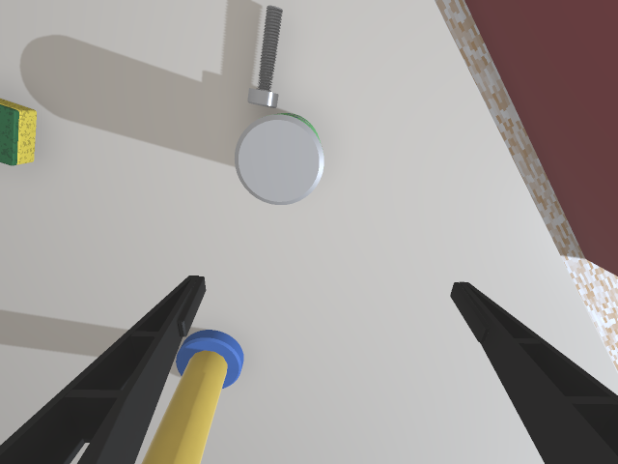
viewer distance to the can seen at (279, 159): 0.27 m
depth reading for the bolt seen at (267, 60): 0.326 m
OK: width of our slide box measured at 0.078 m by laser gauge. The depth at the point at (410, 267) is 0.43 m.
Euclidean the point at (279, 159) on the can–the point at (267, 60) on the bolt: 0.124 m
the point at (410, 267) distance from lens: 0.43 m
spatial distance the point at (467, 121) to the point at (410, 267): 0.184 m
